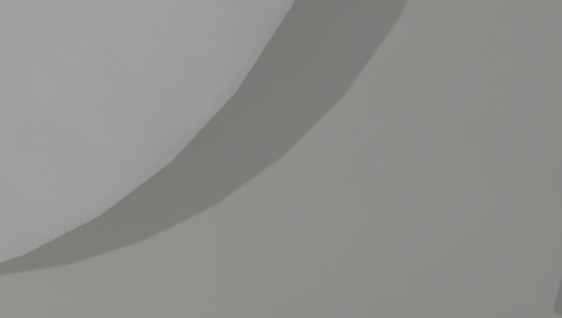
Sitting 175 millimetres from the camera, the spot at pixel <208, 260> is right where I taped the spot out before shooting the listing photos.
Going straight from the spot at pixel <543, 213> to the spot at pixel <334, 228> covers 43 millimetres.
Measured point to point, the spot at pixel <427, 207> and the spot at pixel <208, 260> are 47 millimetres apart.
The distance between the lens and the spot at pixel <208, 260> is 175 millimetres.
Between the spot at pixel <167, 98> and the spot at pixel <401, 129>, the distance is 52 millimetres.
